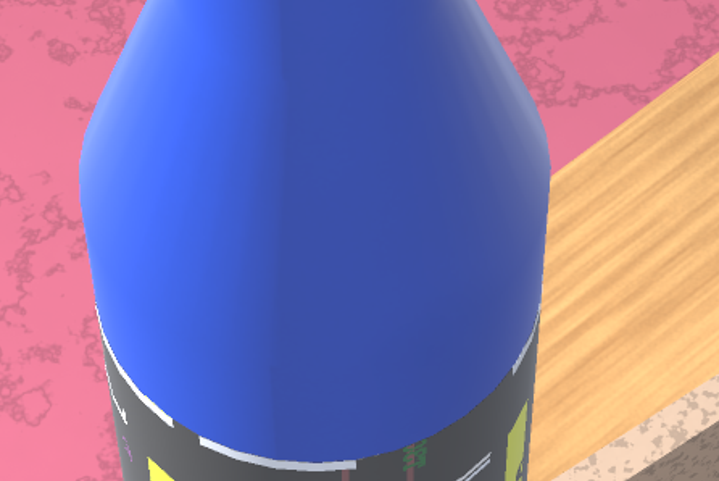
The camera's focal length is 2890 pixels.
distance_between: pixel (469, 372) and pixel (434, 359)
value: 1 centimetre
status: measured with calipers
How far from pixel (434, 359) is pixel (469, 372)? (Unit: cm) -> 1 centimetre
